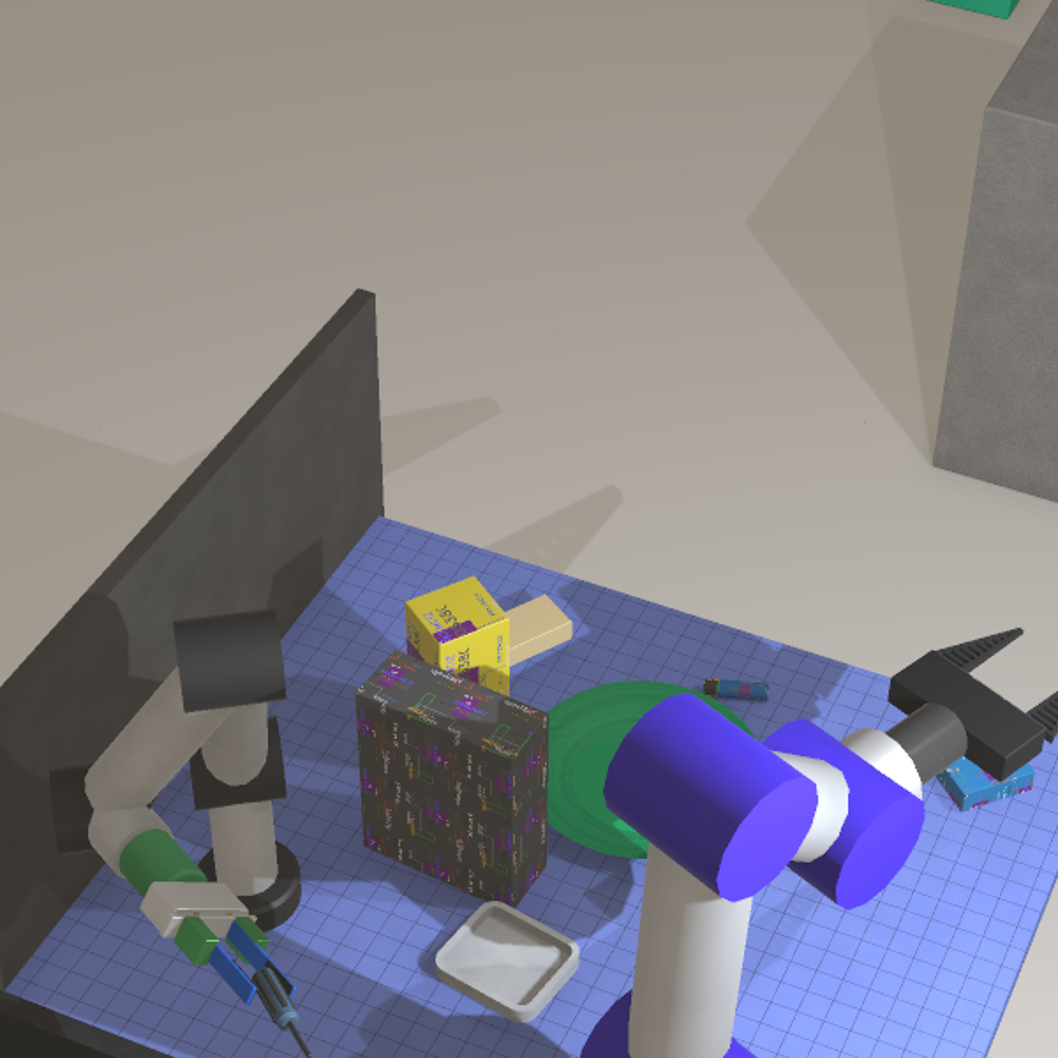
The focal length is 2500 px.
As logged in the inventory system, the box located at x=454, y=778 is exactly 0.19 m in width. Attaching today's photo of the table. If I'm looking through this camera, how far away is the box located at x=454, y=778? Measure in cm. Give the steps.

True size = 19.0 cm (from the question)
Edge pixels: (358, 741), (545, 819)
Size in the image = sqrt((545 - 358)^2 + (819 - 741)^2) = 203 px
Depth = focal length * true size / size in the image = 2500 * 19.0 / 203 = 234.0 cm
